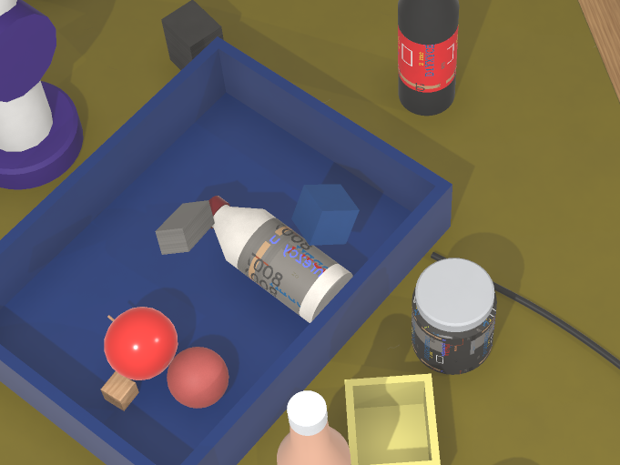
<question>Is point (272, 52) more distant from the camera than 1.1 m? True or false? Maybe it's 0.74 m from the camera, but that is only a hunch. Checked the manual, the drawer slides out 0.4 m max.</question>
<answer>true</answer>
